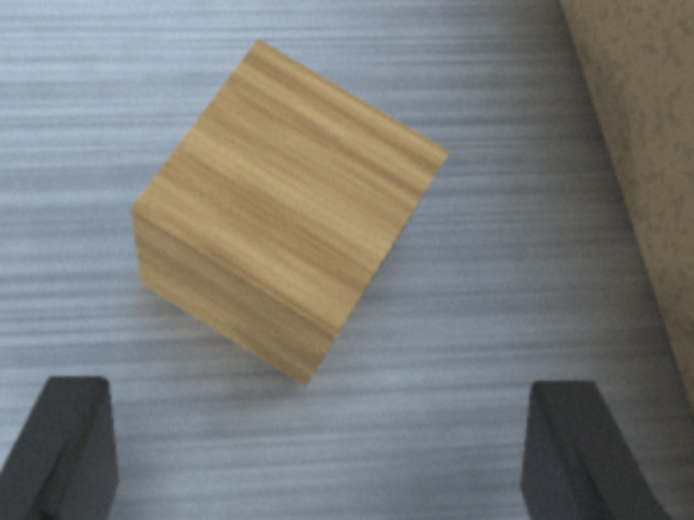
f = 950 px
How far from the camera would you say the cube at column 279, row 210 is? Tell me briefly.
The cube at column 279, row 210 sits about 11.3 cm away.
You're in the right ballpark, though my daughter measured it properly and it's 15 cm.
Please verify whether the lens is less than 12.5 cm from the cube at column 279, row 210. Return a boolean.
false
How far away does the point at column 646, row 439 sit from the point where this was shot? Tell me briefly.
Depth: 18.7 cm.
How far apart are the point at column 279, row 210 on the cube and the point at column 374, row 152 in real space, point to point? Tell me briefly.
It comes to 1.9 cm.
